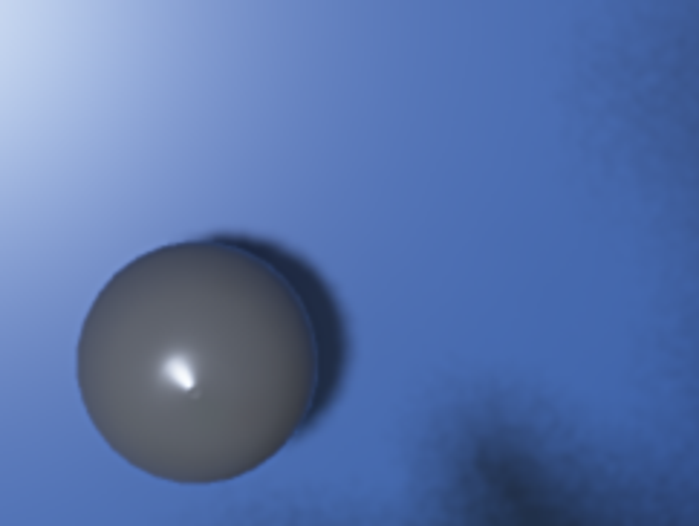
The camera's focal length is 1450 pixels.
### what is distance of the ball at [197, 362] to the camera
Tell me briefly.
Roughly 0.235 meters from the viewpoint.

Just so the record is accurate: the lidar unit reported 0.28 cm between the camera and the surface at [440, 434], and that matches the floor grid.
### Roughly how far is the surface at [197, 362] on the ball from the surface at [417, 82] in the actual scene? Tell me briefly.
approx 0.073 meters

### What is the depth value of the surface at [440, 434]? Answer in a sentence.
That 0.28 cm doesn't fit this picture. I'd estimate 0.285 meters.

